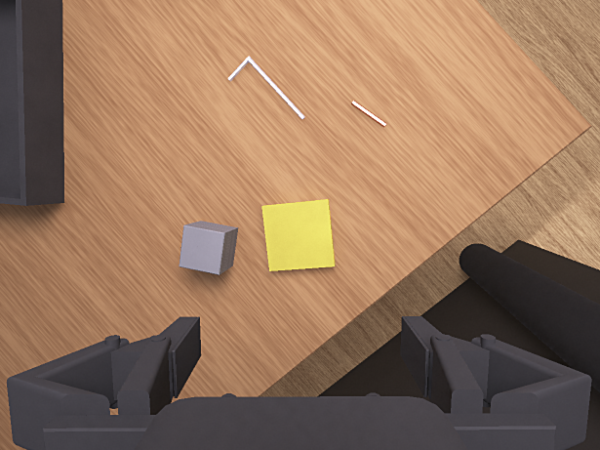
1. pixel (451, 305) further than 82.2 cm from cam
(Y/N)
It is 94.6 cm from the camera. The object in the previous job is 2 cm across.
Y
